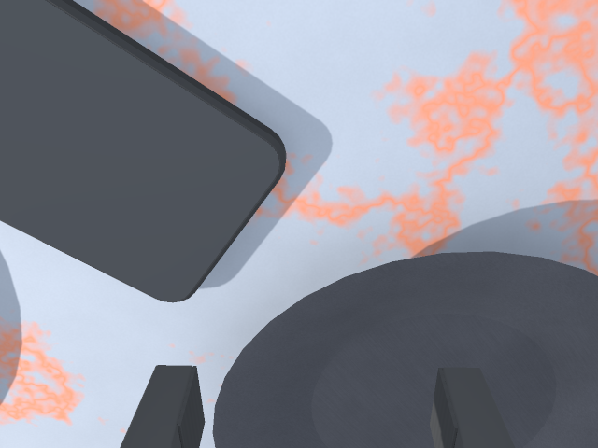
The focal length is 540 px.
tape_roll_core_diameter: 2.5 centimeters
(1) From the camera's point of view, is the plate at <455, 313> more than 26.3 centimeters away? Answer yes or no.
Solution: No
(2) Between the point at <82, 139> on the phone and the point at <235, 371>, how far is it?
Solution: Approx. 9.6 centimeters
